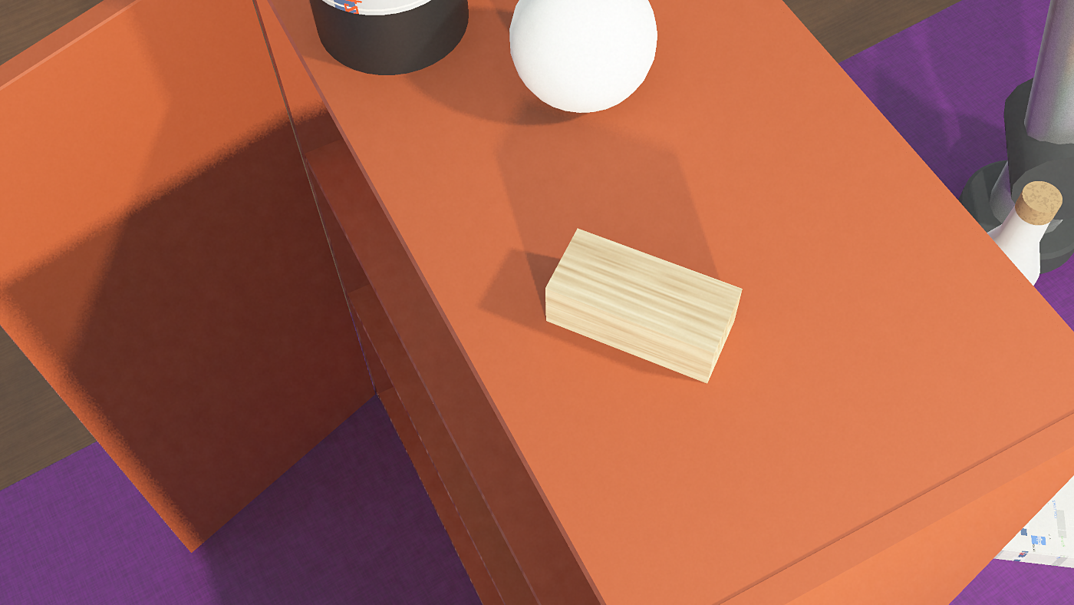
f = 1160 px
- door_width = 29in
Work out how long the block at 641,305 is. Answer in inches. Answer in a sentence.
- My estimate is 3in.
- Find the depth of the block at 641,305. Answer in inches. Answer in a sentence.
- The camera is 18in from the block at 641,305.
